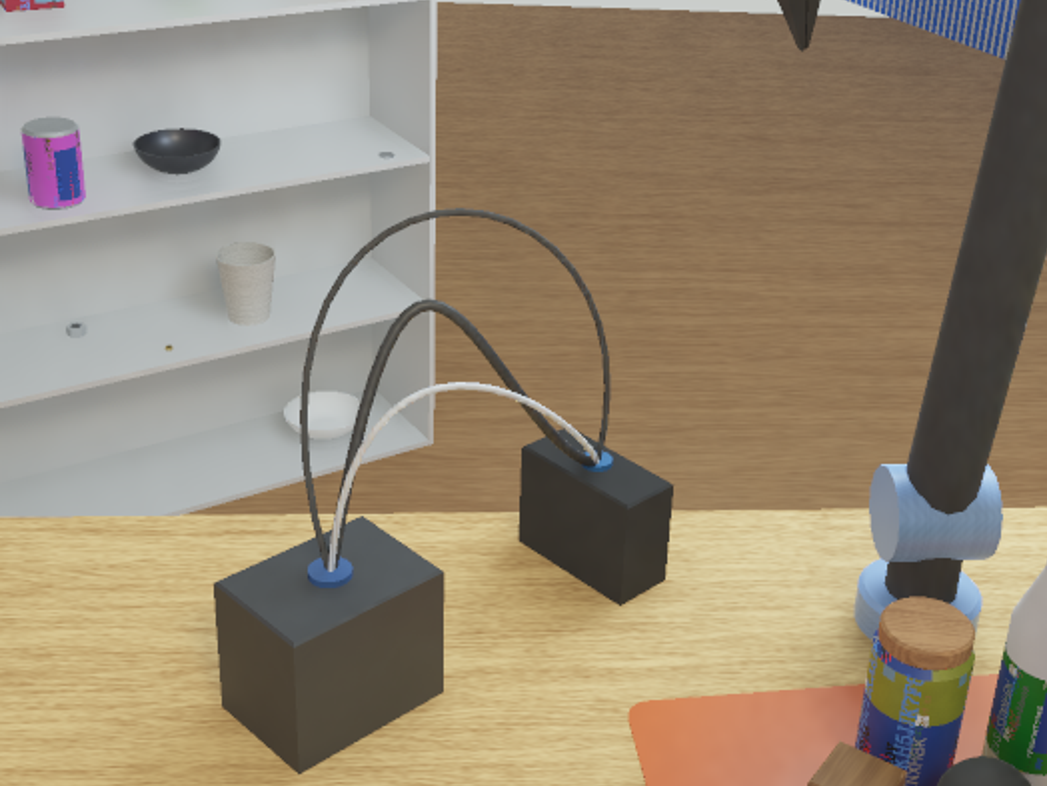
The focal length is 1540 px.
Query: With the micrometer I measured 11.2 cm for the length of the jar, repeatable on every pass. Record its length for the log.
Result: 11.2 cm
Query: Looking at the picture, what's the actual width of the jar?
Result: 6.4 cm
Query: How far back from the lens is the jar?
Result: 98.5 cm
